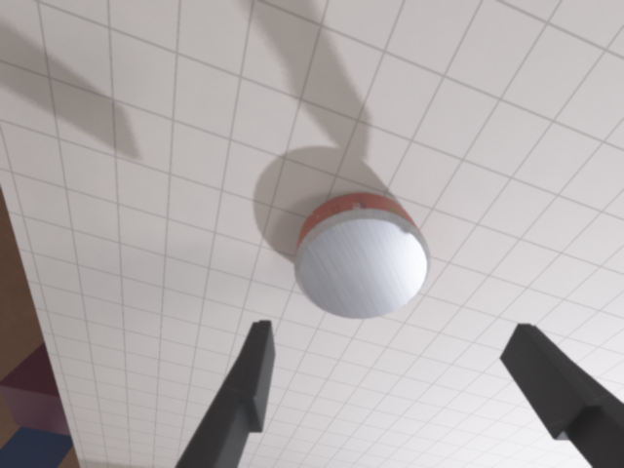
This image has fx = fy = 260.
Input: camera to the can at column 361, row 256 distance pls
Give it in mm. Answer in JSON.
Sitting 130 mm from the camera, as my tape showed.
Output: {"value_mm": 130}
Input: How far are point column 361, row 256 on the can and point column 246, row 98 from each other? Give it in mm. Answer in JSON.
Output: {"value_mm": 94}
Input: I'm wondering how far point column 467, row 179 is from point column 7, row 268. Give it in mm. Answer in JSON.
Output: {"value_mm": 1894}
